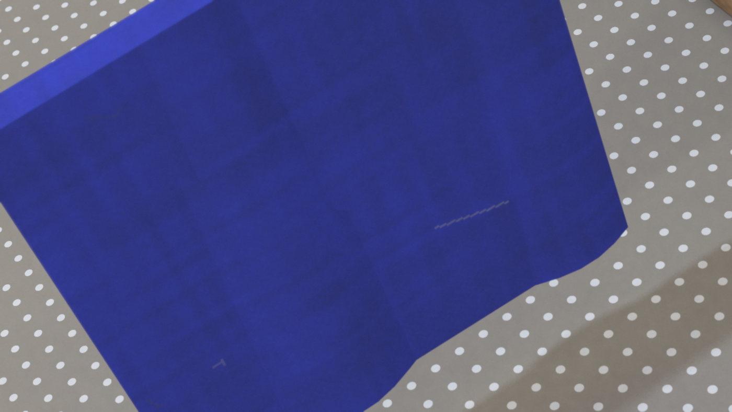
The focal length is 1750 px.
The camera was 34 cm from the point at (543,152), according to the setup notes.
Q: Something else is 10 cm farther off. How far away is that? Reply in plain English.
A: That would be 44 cm.
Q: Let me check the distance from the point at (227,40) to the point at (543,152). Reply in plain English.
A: Straight line: 7.6 cm.
